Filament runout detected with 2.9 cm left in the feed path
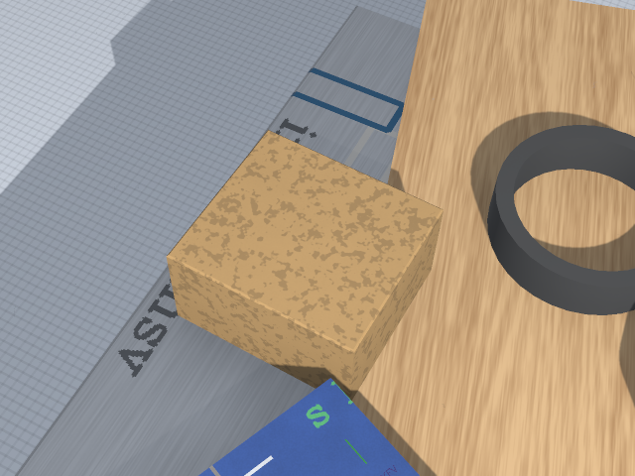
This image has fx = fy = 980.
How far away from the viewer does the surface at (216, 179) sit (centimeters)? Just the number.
130.8
